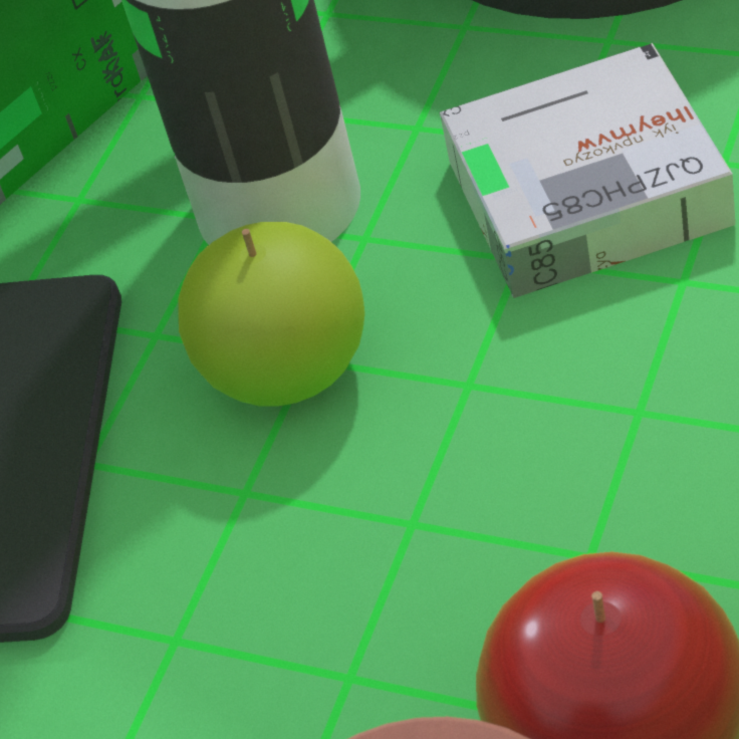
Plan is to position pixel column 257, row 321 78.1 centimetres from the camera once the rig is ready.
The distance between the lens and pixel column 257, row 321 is 63.3 centimetres.
